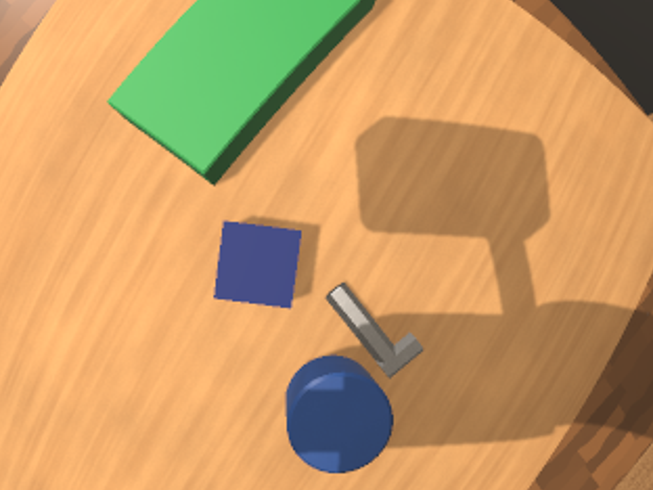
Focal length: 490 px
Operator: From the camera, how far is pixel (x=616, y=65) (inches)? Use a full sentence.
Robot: Relative to the camera, pixel (x=616, y=65) sits at a depth of 21.8 inches.
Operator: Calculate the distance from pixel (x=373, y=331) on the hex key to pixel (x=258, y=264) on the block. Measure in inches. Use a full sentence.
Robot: The vector from pixel (x=373, y=331) on the hex key to pixel (x=258, y=264) on the block has a length of 2.1 inches.
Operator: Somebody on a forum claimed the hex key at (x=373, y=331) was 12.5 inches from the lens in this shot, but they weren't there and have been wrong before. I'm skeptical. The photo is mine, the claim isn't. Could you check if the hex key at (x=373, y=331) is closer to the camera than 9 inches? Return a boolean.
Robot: true
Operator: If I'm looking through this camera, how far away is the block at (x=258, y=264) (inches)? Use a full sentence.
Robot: Measured from the camera, the block at (x=258, y=264) is 6.2 inches away.
